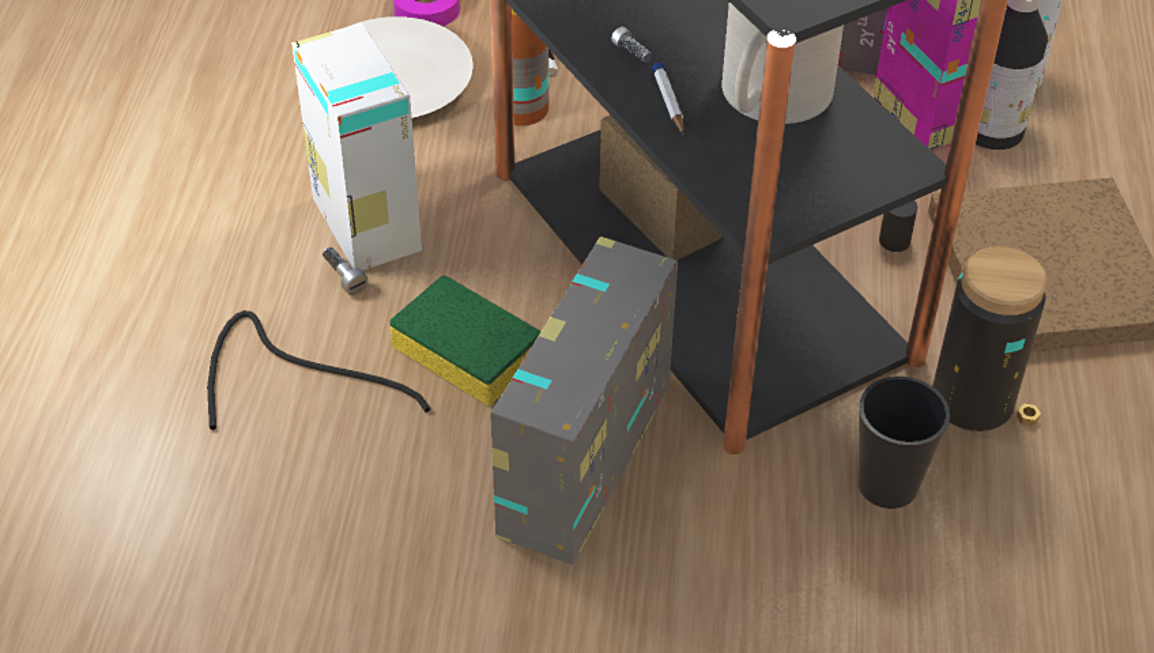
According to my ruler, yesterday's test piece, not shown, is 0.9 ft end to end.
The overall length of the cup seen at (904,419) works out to 0.3 ft.
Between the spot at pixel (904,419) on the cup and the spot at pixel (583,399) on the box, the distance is 0.9 ft.
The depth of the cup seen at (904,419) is 4.6 ft.
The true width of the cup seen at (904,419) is 0.2 ft.
